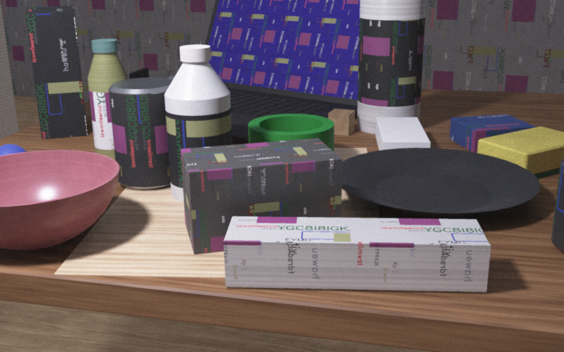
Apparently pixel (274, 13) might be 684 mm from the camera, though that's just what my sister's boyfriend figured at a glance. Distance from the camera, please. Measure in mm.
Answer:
1160 mm.
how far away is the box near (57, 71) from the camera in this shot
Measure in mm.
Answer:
907 mm.
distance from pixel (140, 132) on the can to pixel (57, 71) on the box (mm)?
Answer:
277 mm.
